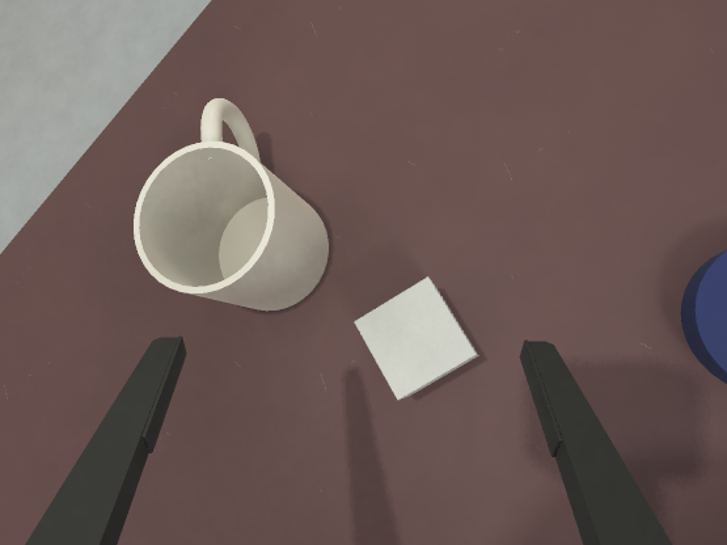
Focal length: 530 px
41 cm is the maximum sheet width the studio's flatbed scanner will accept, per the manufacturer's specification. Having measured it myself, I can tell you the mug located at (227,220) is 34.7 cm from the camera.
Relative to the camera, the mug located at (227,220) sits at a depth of 34.7 cm.
